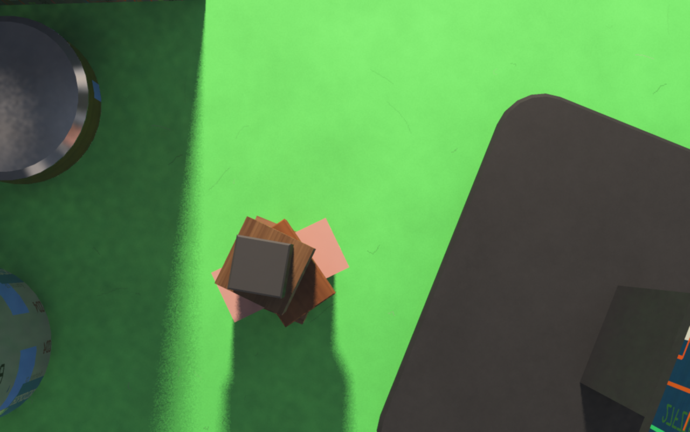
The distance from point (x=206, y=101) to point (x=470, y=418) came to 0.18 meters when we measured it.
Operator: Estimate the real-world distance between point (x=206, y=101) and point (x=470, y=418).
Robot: Straight-line distance, point (x=206, y=101) to point (x=470, y=418): 0.18 meters.
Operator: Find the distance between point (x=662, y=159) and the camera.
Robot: The camera sees point (x=662, y=159) at a depth of 0.417 meters.
